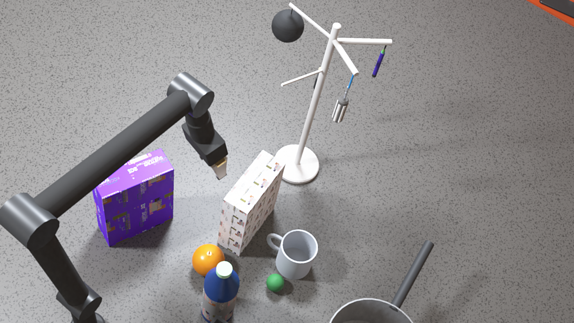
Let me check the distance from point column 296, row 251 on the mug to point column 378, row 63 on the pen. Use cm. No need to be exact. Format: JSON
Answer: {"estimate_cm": 47}
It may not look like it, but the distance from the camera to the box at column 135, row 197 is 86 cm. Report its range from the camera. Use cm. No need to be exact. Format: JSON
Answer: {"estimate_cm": 86}
